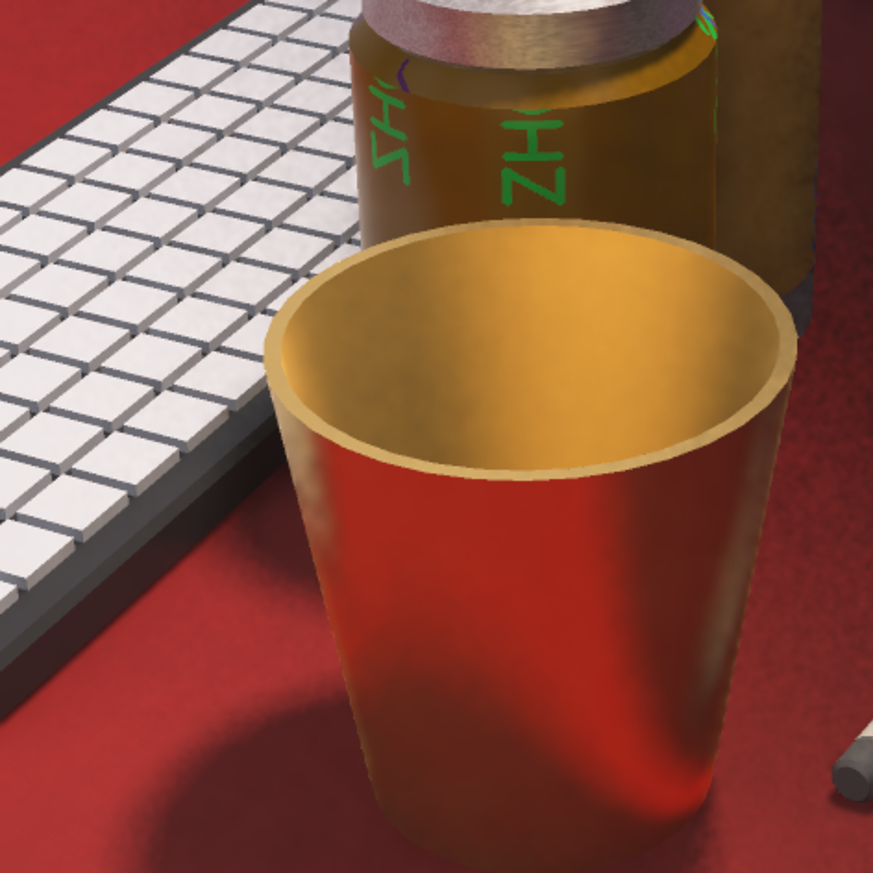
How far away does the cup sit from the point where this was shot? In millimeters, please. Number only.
482

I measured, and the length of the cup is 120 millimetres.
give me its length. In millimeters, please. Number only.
120

